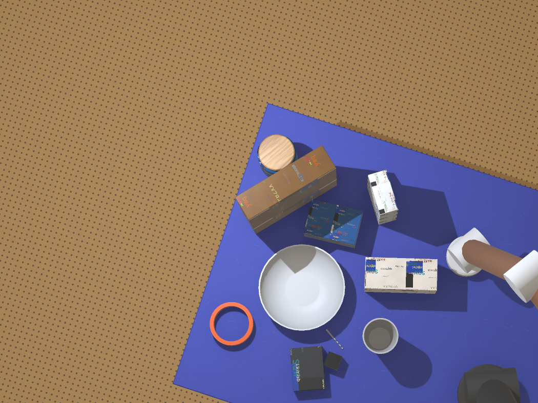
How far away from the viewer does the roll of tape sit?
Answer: about 361 centimetres
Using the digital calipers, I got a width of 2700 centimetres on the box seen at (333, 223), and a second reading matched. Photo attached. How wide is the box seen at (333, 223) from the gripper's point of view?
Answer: Roughly 11 centimetres. The 2700 centimetres figure must have the wrong number or unit.
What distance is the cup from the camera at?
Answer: about 362 centimetres
